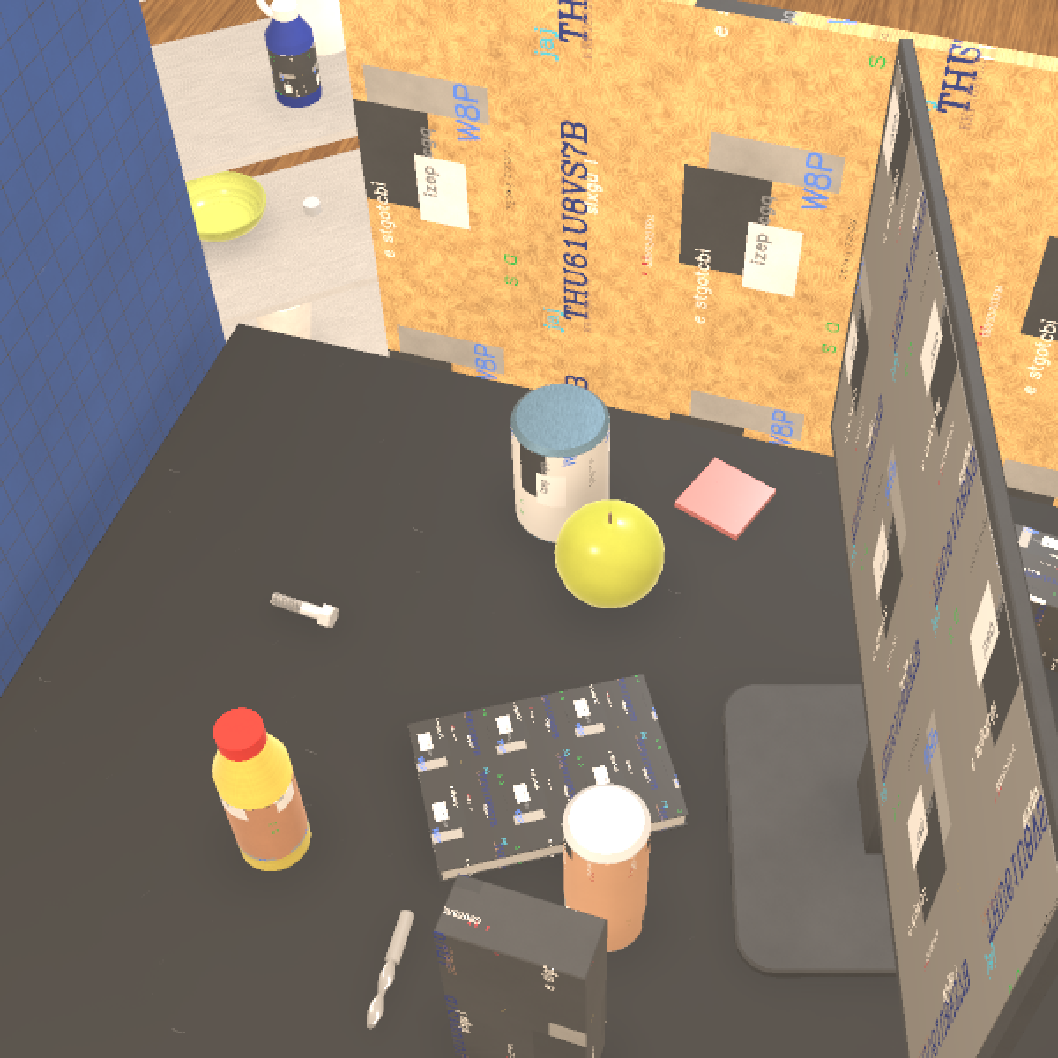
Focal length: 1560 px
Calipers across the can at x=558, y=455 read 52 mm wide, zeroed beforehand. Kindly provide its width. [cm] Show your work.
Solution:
Physical span = 5.2 cm (from the question)
So the width is 5.2 cm.
